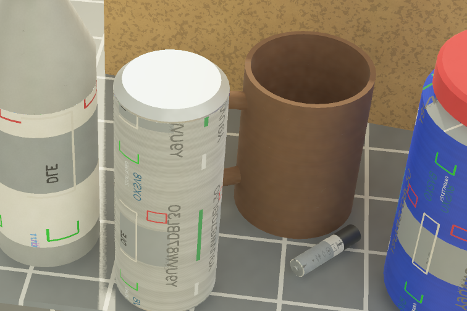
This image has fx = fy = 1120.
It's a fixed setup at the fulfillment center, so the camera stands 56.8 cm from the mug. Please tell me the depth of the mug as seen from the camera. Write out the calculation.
Distance from the camera = 56.8 cm (from the question)
There's nothing to calculate: the depth is 56.8 cm.
